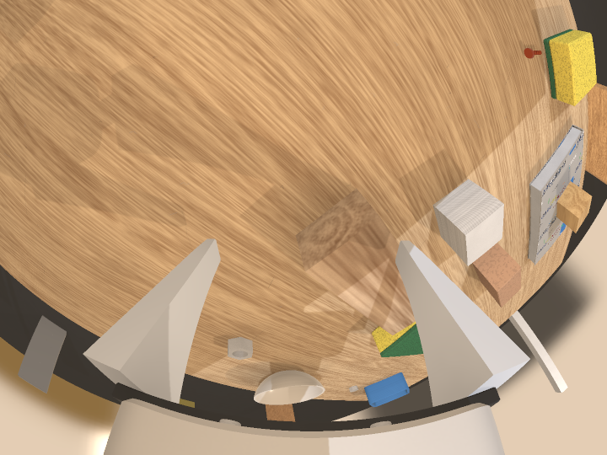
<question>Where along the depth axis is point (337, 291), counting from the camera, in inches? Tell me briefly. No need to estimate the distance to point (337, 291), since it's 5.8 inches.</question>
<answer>5.8 inches from the camera.</answer>
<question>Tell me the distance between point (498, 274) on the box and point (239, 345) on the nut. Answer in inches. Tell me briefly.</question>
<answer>Straight line: 11.1 inches.</answer>
